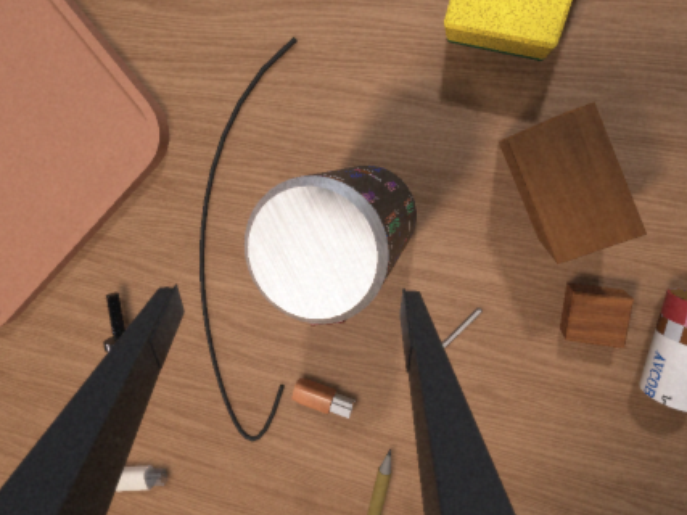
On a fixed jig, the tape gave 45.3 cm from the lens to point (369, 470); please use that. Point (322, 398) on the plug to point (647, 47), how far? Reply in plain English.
Straight-line distance, point (322, 398) on the plug to point (647, 47): 38.5 cm.

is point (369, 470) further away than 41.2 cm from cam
yep

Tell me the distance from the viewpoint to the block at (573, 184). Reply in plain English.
Along the camera's viewing axis, the block at (573, 184) is 27.2 cm out.

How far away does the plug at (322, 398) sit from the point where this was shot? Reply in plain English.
The plug at (322, 398) sits 42.7 cm from the camera.

